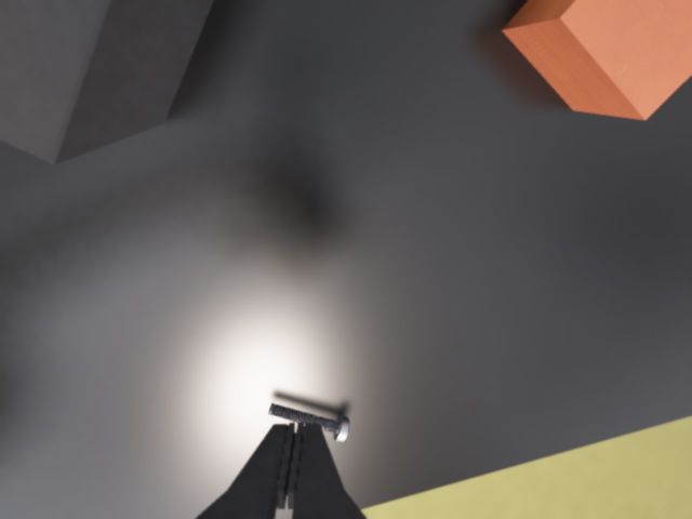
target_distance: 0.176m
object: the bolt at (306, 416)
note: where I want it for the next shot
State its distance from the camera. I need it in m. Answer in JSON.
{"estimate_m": 0.221}
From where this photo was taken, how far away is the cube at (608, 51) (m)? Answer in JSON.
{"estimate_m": 0.14}
